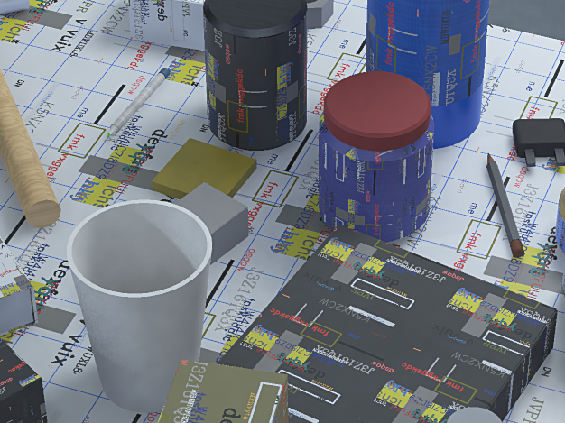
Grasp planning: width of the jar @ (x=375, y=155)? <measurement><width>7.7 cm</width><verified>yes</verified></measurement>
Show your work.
Actual size ≈ 7.7 cm (as stated)
So the width is 7.7 cm.
